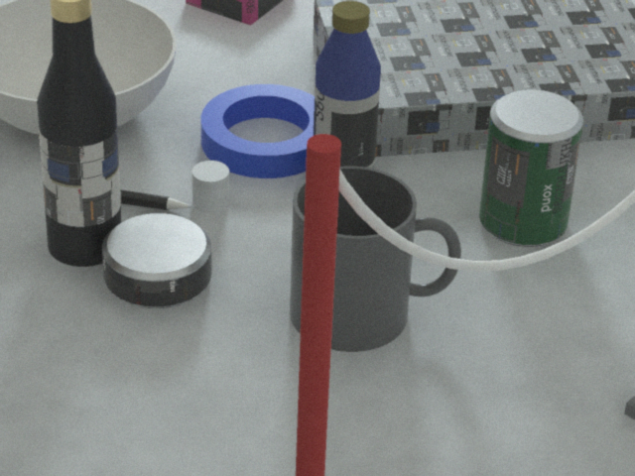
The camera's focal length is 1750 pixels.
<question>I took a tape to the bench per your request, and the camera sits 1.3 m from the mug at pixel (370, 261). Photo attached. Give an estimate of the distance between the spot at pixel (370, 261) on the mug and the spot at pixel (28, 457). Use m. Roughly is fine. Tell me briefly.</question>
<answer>Straight line: 0.3 m.</answer>
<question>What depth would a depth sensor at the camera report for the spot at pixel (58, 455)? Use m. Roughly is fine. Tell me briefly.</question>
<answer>Depth: 1.2 m.</answer>
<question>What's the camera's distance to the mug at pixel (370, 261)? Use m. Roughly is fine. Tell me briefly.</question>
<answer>Based on your figure, 1.3 m.</answer>
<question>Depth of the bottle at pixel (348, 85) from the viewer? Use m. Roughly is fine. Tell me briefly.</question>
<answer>Depth: 1.4 m.</answer>
